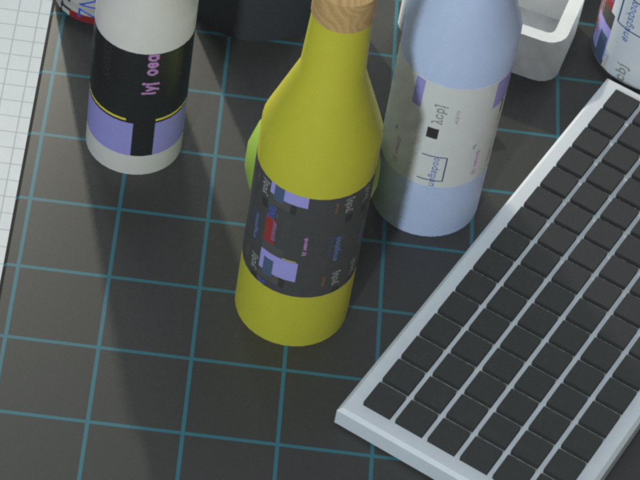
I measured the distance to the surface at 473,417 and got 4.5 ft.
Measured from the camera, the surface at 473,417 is 4.5 ft away.
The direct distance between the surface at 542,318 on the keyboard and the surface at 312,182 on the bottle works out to 0.6 ft.
